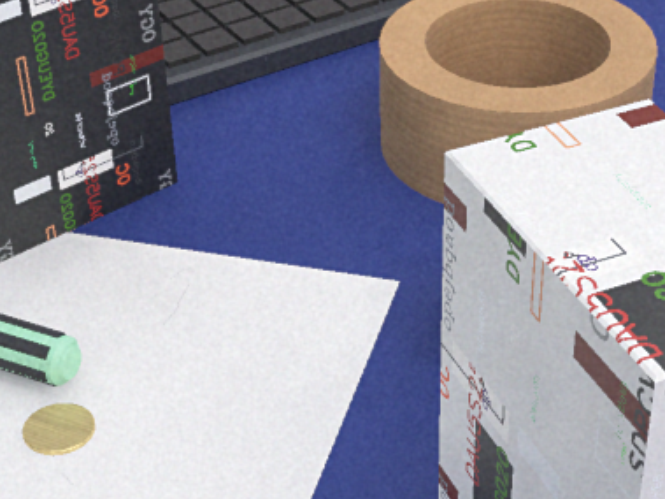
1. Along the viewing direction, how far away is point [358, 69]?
~70.5 centimetres
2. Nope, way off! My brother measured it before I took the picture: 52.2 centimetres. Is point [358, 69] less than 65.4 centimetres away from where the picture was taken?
Yes
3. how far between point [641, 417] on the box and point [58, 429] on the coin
~18.8 centimetres
